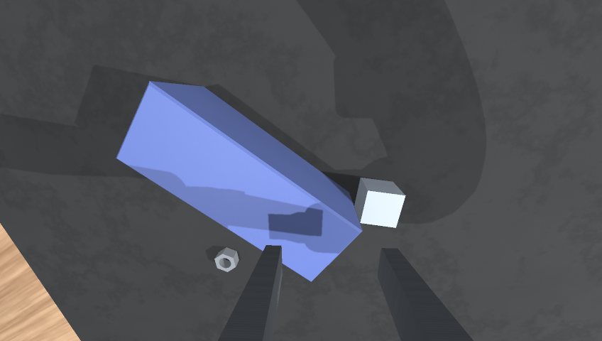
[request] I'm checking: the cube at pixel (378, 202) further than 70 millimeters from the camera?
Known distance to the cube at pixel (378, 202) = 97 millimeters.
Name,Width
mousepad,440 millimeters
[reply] Yes
